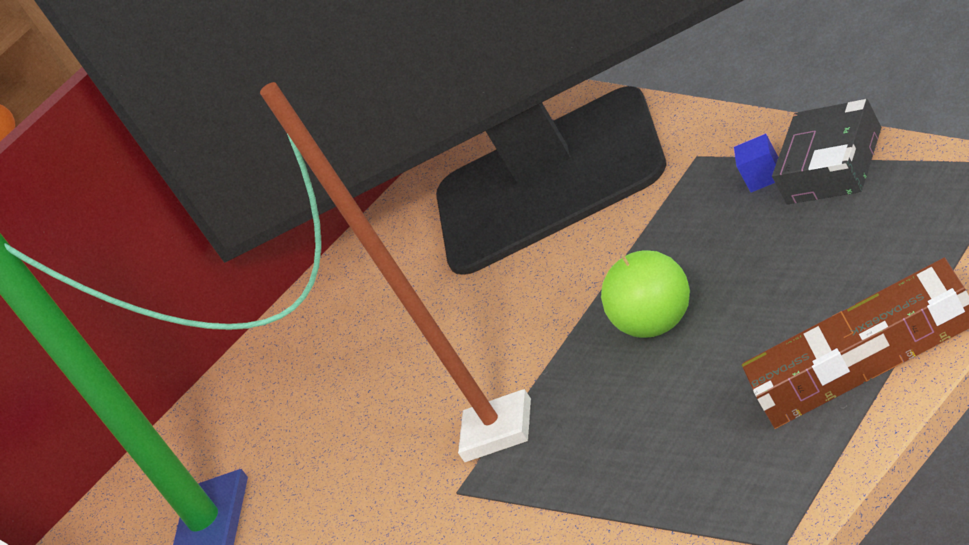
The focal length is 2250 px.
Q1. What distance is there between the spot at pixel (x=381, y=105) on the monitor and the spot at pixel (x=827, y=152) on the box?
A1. I get 0.42 meters.

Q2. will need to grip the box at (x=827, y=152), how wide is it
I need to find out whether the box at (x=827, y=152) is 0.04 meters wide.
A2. Somewhere near 0.08 meters.

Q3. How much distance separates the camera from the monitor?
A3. Somewhere near 2.02 meters.

